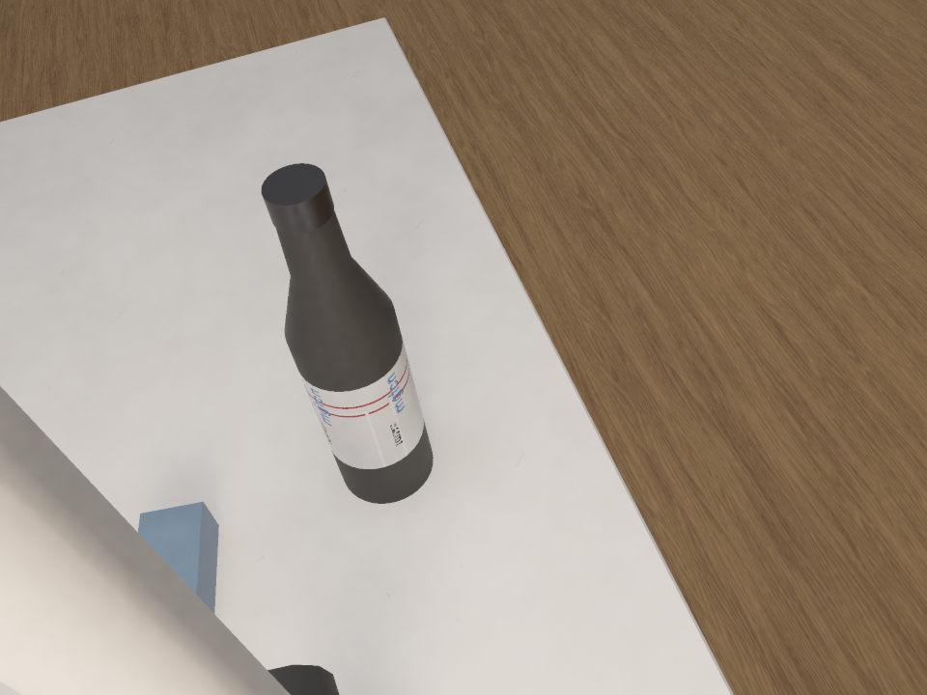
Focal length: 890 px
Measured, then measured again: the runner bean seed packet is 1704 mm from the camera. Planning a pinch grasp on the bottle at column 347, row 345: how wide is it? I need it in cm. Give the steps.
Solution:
Depth ≈ 46.5 cm
Opposite edges: (292, 353), (395, 312)
Span in the image = √((395 − 292)² + (353 − 312)²) = 111 px
Actual span = depth × span in the image / focal length = 46.5 × 111 / 890 = 5.8 cm
